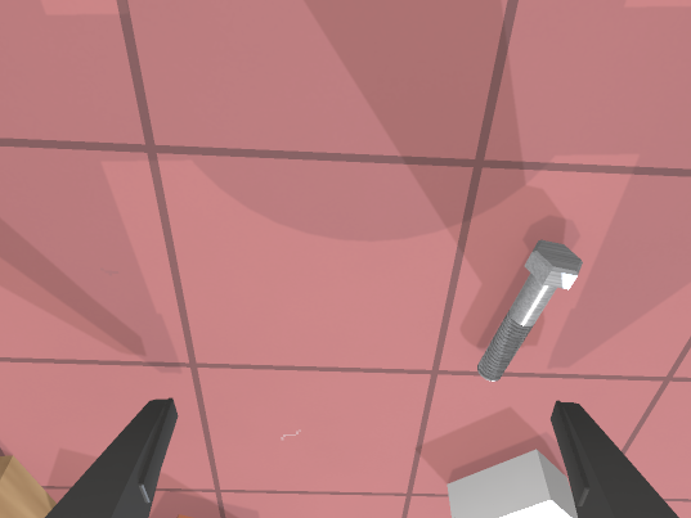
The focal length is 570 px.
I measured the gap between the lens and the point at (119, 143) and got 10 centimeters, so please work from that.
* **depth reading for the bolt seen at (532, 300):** 11.3 centimeters
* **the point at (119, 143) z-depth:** 10 centimeters
